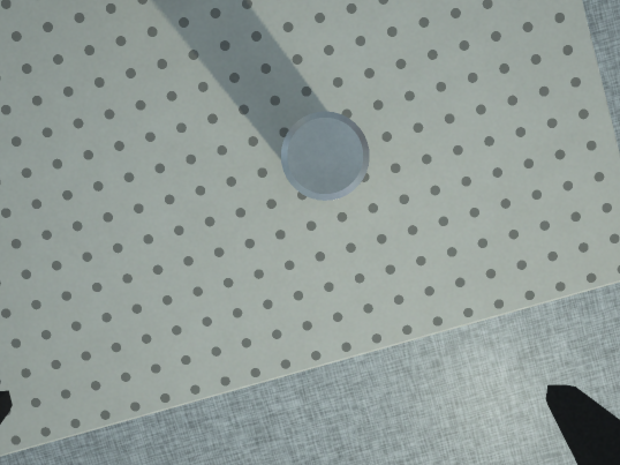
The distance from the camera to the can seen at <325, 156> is 35.4 centimeters.
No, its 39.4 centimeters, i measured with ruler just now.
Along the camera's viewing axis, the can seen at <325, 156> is 39.4 centimeters out.
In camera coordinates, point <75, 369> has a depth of 56.5 centimeters.
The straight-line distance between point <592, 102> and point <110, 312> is 47.9 centimeters.
